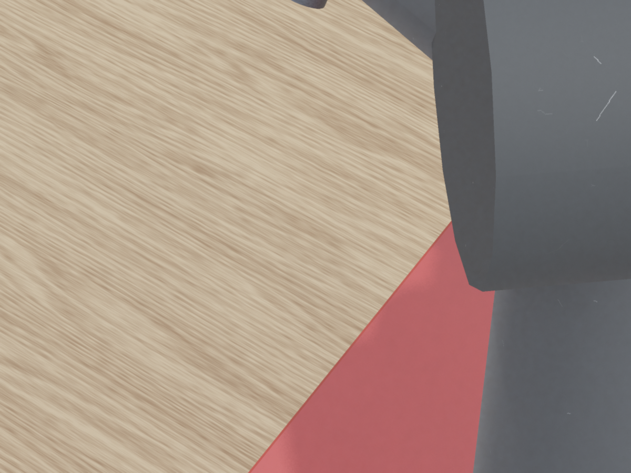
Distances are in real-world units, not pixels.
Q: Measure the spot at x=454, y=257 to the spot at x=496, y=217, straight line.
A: They're about 67.4 cm apart.
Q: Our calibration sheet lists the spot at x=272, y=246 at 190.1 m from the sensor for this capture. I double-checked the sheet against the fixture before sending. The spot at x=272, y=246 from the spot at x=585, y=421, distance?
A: I'd say 136.7 cm.
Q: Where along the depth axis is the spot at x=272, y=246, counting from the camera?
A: I think there's been a mix-up: it looks like 190.1 cm, not 190.1 m.
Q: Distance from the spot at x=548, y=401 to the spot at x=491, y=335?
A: I'd say 3.4 cm.
